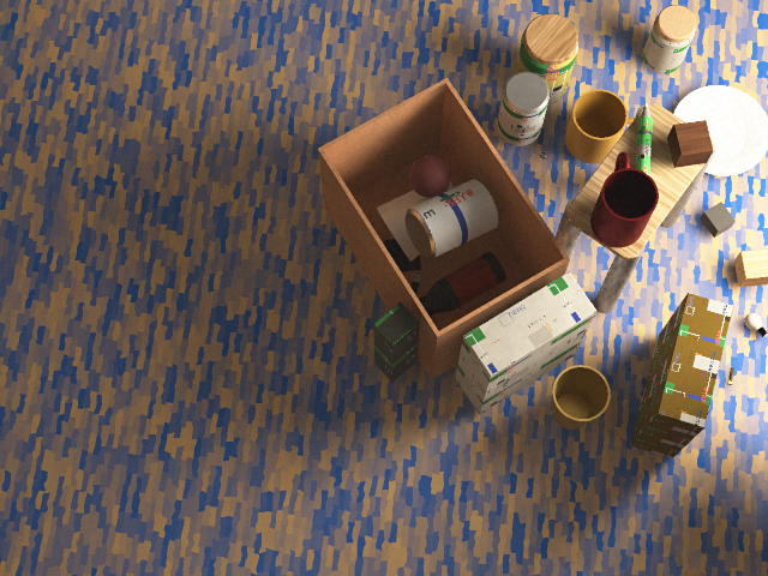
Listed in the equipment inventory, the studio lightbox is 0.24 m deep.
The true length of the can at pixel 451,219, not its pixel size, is 0.12 m.
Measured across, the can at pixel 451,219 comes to 0.07 m.
